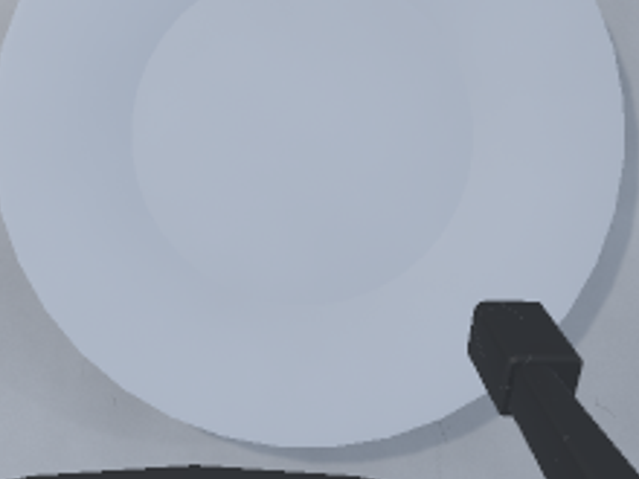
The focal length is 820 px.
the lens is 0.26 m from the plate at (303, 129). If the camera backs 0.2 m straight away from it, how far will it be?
0.46 m

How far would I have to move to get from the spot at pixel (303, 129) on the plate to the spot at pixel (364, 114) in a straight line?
0.02 m

